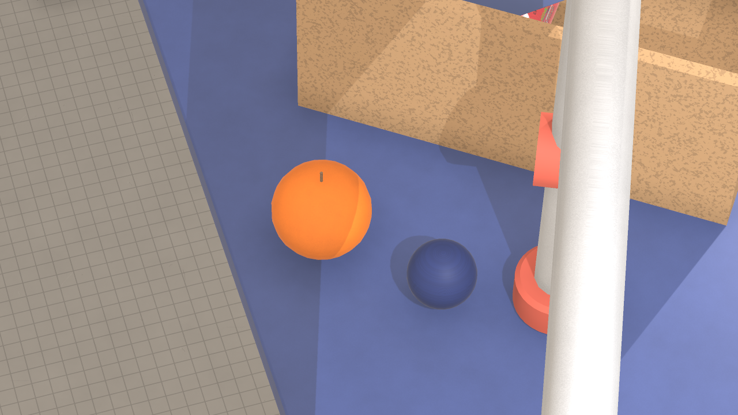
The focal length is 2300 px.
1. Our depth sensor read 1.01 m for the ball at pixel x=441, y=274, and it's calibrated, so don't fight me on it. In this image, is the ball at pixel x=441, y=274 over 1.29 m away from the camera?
no
